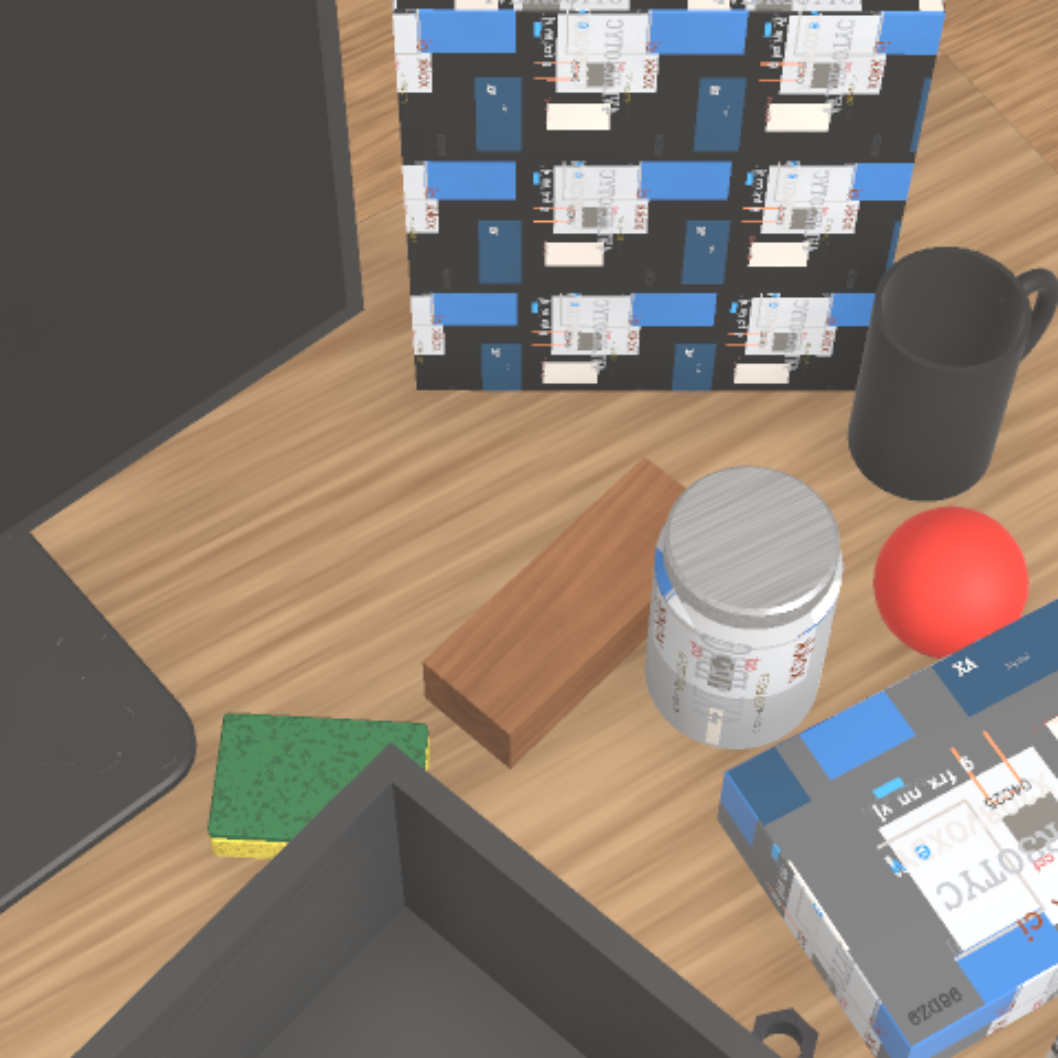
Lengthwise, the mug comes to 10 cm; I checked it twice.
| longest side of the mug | 10 cm |
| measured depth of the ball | 87 cm |
